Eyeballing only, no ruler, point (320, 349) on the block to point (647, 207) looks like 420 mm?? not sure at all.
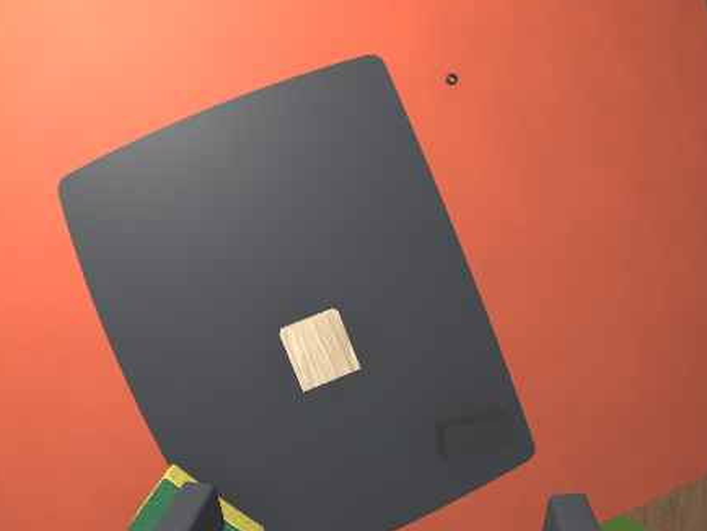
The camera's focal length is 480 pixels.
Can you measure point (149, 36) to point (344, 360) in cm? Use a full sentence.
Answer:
The vector from point (149, 36) to point (344, 360) has a length of 32.3 cm.
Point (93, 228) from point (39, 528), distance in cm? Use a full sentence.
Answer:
The distance from point (93, 228) to point (39, 528) is 28 cm.
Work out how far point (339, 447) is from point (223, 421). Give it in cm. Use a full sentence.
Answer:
A string stretched from point (339, 447) to point (223, 421) would measure 9.7 cm.
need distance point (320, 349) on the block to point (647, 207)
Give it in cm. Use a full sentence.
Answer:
The distance from point (320, 349) on the block to point (647, 207) is 35.8 cm.
